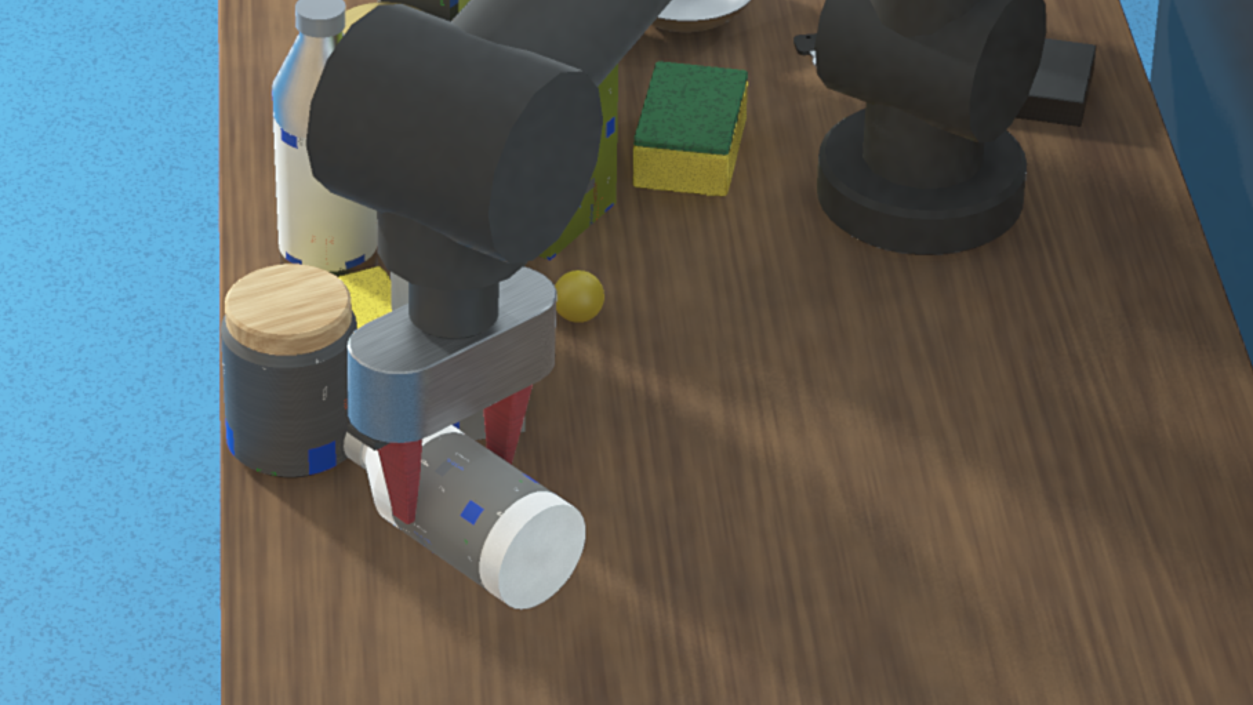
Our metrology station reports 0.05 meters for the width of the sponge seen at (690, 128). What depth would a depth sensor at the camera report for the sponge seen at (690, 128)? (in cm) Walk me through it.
True size ≈ 5.0 cm (from the question)
Opposite edges: (638, 123), (741, 134)
Size in pixels = √((741 - 638)² + (134 - 123)²) = 104 px
Focal length ≈ 3880 px
Distance from the camera = focal length × true size / size in pixels = 3880 × 5.0 / 104 = 186.5 cm
